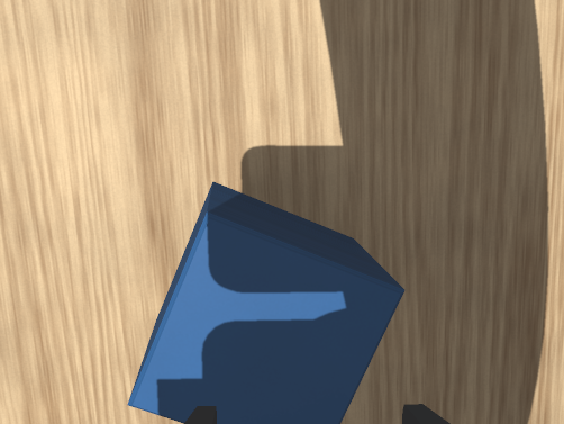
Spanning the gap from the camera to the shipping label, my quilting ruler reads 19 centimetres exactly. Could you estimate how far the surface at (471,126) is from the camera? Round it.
about 20 centimetres
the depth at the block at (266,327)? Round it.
about 14 centimetres
